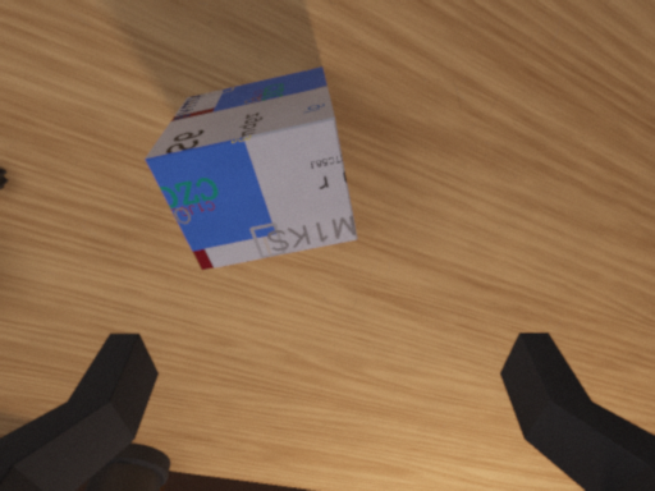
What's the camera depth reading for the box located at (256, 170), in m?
0.177 m
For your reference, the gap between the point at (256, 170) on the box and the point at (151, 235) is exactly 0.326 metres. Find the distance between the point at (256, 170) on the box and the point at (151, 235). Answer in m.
0.326 m
